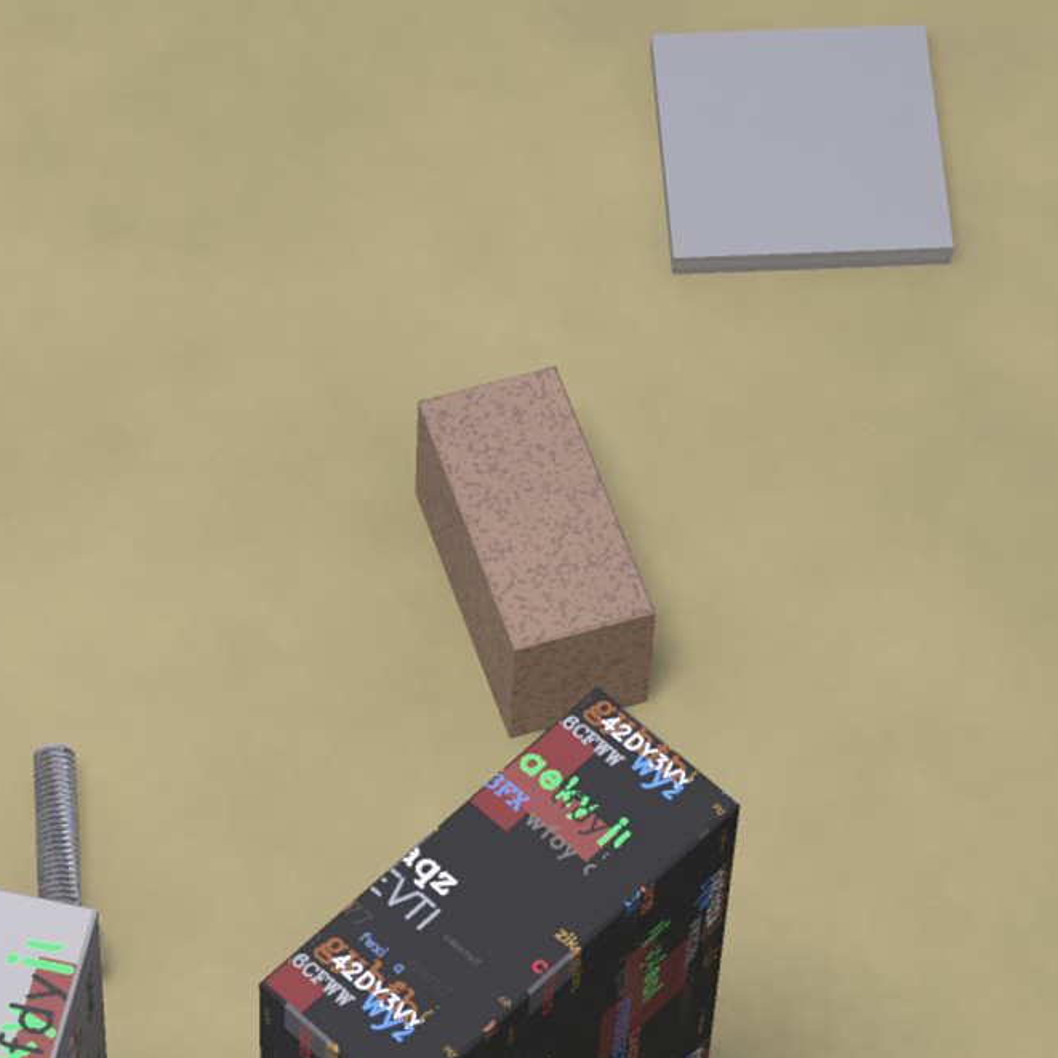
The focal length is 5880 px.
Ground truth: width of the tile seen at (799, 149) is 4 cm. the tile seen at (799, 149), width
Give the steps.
Real size ≈ 4.0 cm (from the question)
No estimate is needed, so the answer is 4.0 cm.
